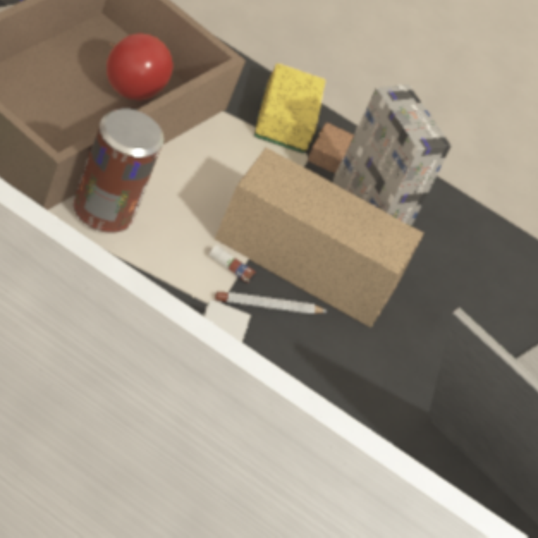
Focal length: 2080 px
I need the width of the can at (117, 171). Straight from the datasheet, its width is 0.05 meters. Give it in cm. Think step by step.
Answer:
True size ~ 5.0 cm (from the question)
There's nothing to calculate: the width is 5.0 cm.
